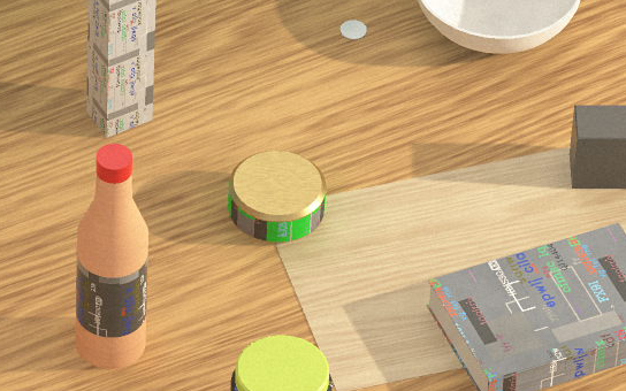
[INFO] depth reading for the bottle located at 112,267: 5 m.
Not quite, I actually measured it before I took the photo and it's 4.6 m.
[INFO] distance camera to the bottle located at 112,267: 4.6 m.
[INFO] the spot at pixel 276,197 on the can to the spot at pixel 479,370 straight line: 0.2 m.
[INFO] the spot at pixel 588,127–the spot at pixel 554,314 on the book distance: 0.2 m.
